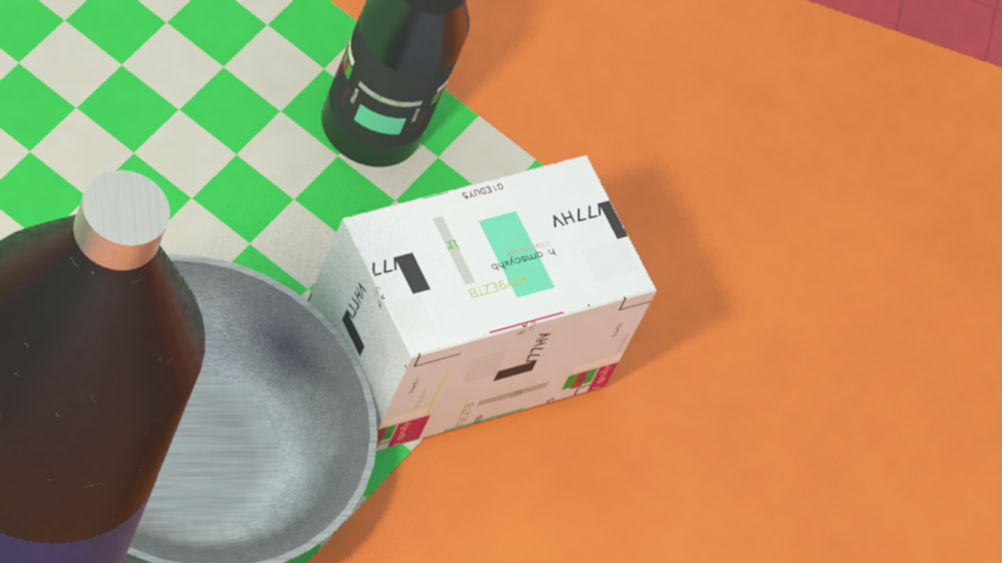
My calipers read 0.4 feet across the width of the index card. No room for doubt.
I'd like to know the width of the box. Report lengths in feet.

0.4 feet

